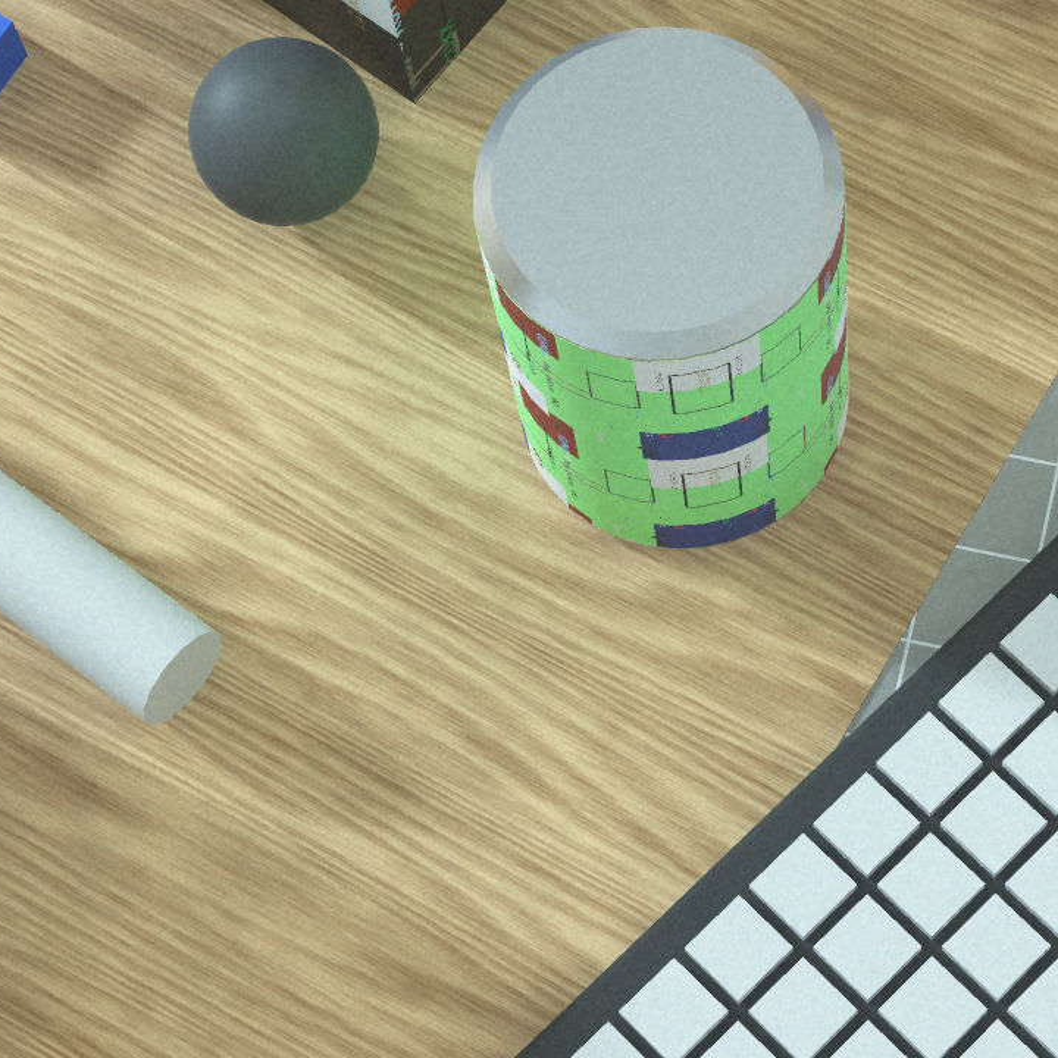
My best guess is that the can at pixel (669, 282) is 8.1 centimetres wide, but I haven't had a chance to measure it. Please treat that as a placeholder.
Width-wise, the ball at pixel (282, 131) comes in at 4.2 centimetres.
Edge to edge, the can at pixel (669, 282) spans 7.1 centimetres.
